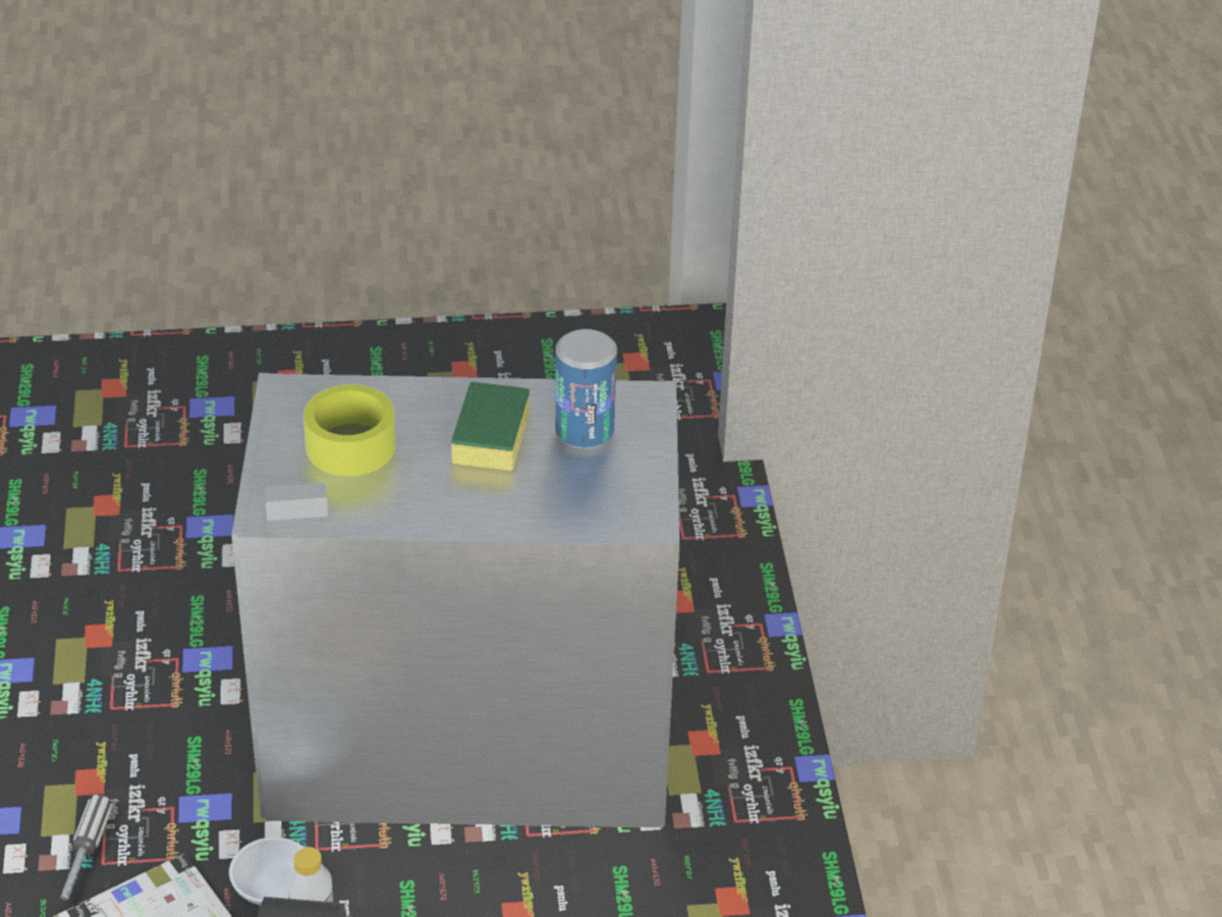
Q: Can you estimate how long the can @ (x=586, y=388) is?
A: 0.13 m
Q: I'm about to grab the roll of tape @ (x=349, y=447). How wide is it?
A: 0.1 m
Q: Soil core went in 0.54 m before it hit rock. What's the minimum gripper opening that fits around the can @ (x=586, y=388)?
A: 0.07 m
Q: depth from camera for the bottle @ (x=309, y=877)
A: 2.84 m
